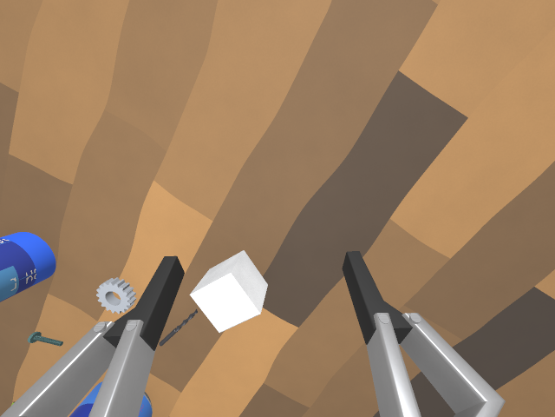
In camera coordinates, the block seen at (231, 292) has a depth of 5.5 in.
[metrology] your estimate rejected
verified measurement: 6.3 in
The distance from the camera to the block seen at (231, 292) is 6.3 in.
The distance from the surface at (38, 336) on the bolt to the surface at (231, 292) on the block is 10.4 in.
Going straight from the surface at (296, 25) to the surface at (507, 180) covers 7.3 in.
